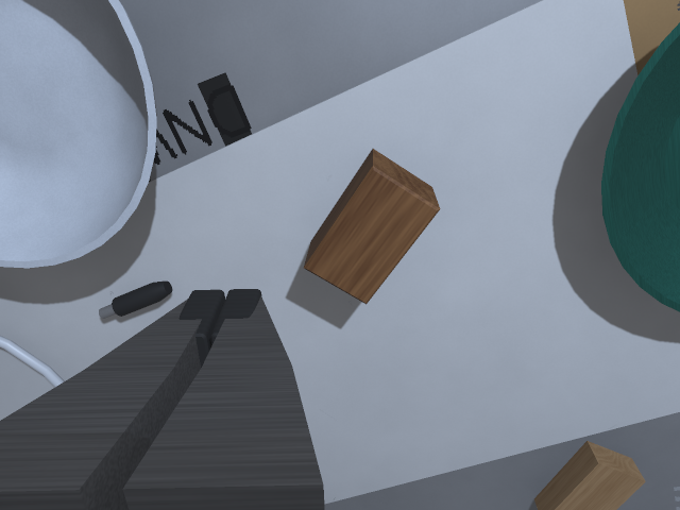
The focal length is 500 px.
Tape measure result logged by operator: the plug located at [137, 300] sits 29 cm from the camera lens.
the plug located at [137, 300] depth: 29 cm
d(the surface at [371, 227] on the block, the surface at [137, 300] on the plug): 14.9 cm
